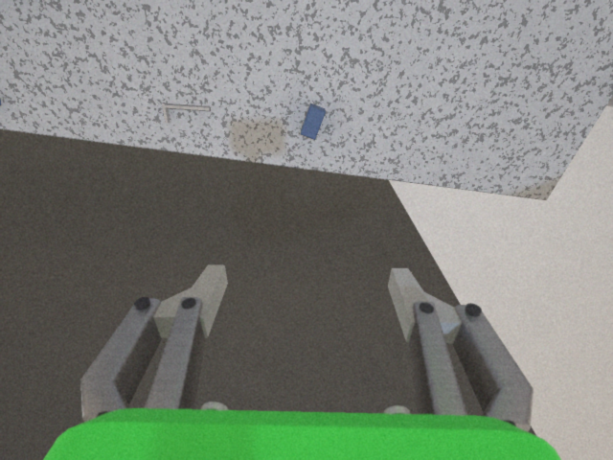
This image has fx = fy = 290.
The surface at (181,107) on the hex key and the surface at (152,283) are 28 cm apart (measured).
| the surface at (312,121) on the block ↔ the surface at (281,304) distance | 27.7 cm. |
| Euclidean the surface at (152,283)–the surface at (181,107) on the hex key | 28 cm. |
